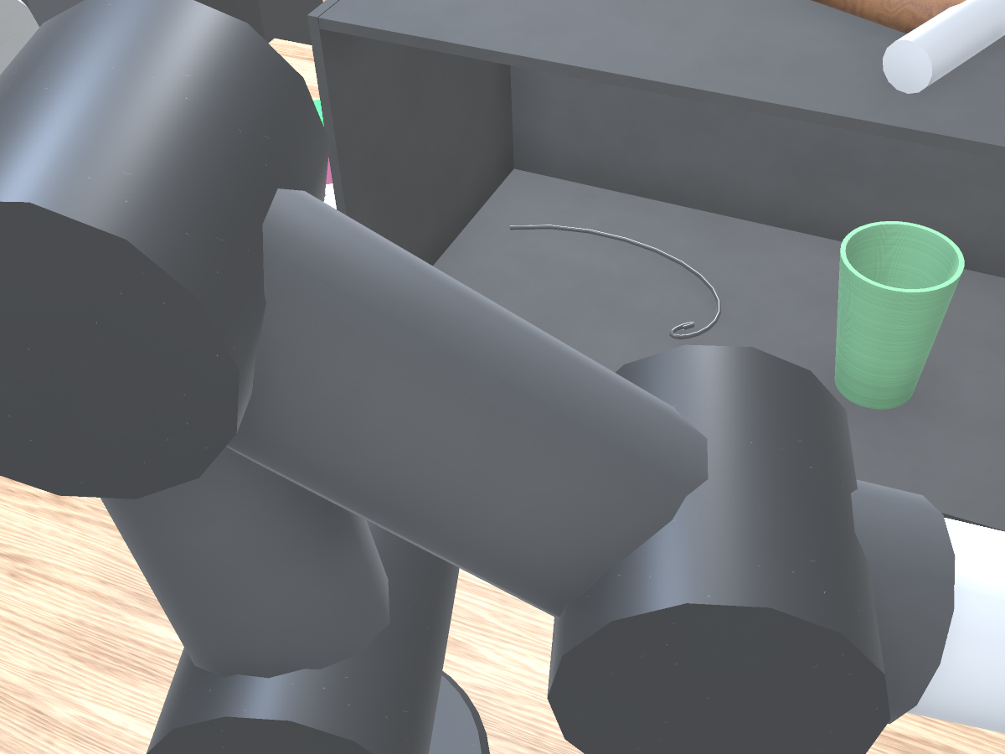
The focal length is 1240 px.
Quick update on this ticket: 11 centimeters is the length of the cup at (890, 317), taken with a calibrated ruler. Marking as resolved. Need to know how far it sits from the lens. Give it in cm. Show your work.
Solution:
Actual size ≈ 11.0 cm (given)
Edge pixels: (895, 406), (903, 222)
Apparent size = sqrt((903 - 895)^2 + (406 - 222)^2) = 184 px
Depth = focal length * actual size / apparent size = 1240 * 11.0 / 184 = 74.1 cm
